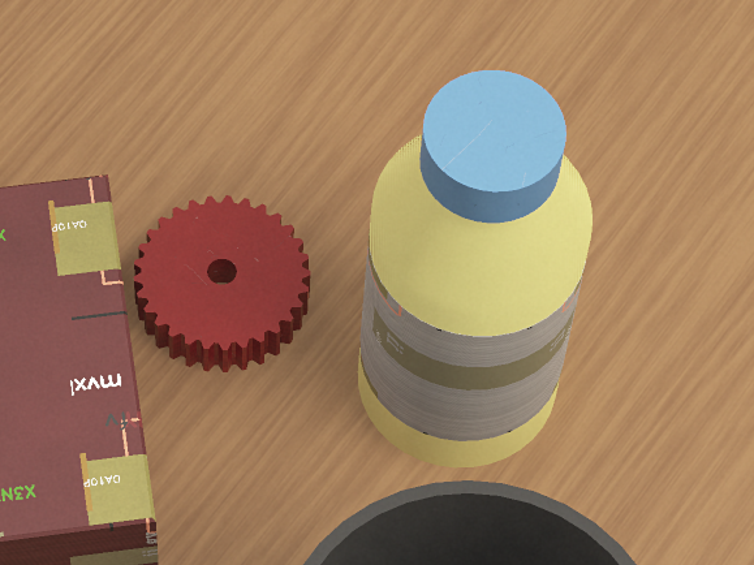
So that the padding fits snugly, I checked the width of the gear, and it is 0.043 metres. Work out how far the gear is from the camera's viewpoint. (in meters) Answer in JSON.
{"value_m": 0.701}
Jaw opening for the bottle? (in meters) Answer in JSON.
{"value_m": 0.048}
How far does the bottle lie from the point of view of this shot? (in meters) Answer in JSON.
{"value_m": 0.618}
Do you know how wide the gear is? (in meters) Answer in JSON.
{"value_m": 0.043}
